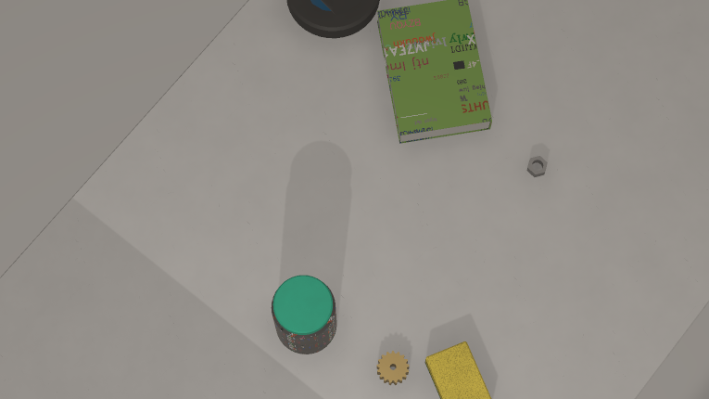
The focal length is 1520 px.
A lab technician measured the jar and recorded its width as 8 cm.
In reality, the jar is 8 cm wide.
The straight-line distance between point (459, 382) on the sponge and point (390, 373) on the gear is 9 cm.
